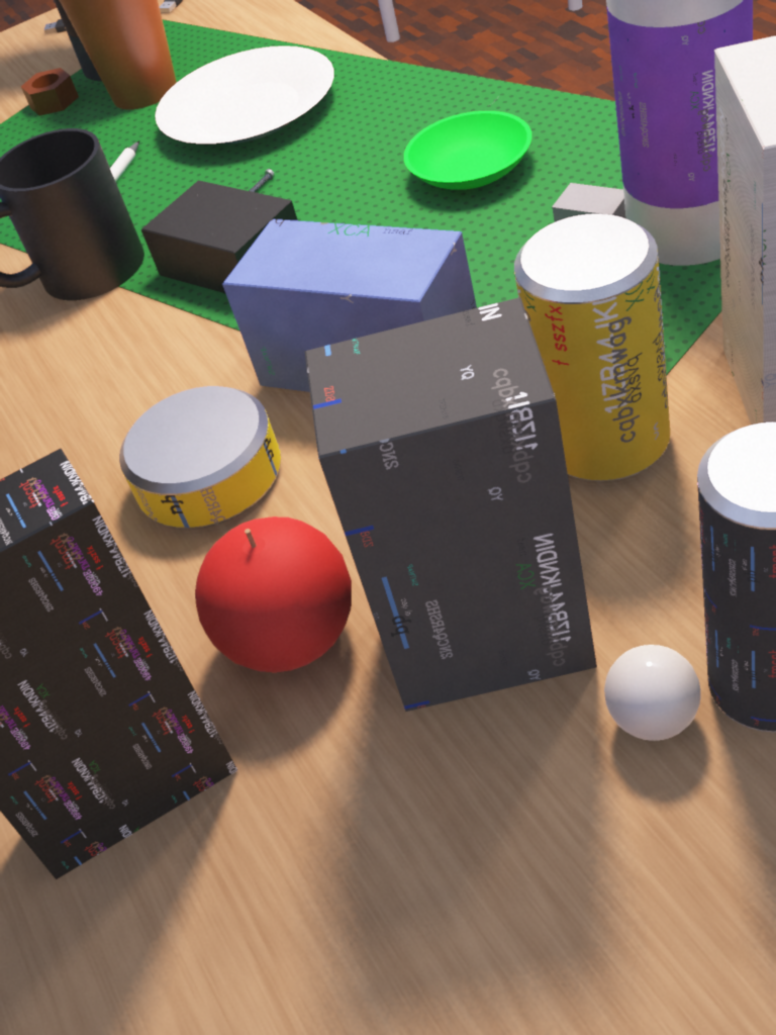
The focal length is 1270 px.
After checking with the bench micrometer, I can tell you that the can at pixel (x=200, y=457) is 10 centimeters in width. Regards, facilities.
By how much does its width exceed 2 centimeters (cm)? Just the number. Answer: 8
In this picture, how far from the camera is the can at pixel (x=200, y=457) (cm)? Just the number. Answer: 83.1
